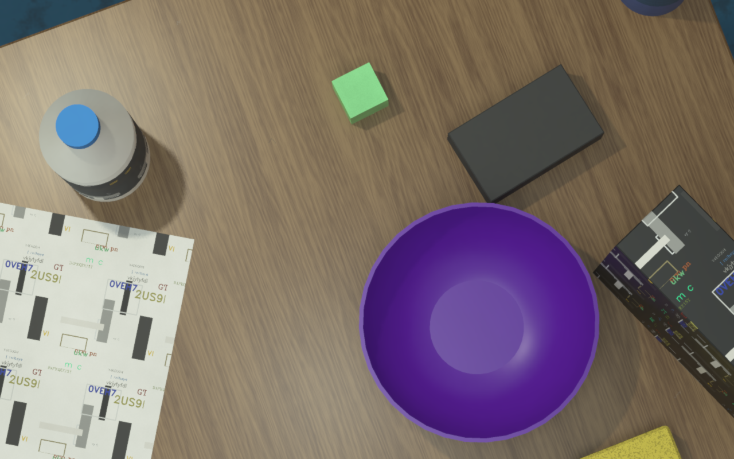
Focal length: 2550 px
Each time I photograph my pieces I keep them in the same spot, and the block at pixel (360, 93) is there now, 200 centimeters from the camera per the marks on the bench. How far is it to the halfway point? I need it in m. 1
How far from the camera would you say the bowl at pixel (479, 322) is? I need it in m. 2.01
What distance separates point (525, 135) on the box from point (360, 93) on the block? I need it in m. 0.13
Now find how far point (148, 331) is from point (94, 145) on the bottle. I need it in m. 0.2
